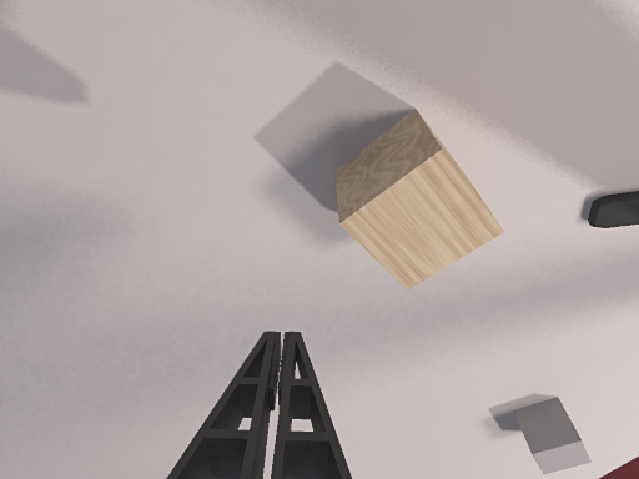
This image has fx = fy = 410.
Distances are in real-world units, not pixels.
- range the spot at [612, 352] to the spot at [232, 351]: 252 mm
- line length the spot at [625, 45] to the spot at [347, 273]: 161 mm
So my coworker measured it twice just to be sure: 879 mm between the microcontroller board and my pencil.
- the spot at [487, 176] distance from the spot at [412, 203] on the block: 67 mm
